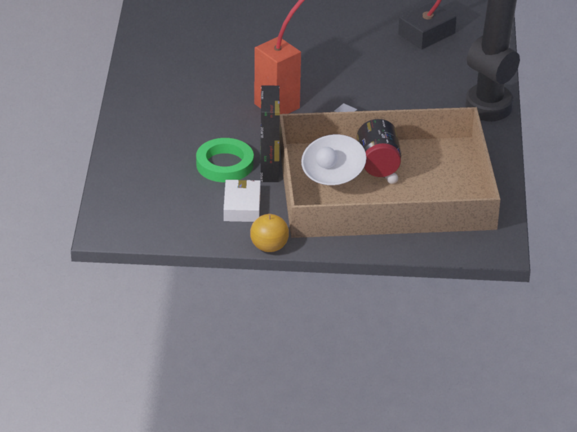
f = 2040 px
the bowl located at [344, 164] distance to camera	4.02 m.
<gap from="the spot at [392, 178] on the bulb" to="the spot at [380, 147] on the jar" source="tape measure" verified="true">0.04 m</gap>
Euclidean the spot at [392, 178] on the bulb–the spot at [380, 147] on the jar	0.04 m.
